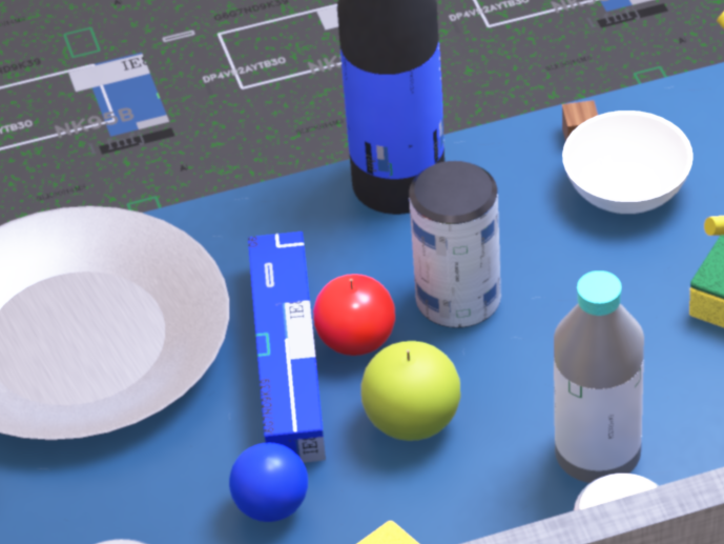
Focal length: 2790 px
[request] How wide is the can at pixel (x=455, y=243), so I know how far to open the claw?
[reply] approximately 0.06 m
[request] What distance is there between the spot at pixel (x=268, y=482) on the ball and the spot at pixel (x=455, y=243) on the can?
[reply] approximately 0.24 m
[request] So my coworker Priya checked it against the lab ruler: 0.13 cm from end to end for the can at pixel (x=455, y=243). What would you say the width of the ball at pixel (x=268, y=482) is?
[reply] approximately 0.06 m
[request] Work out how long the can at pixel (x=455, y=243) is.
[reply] That 0.13 cm doesn't fit this picture. I'd estimate 0.13 m.
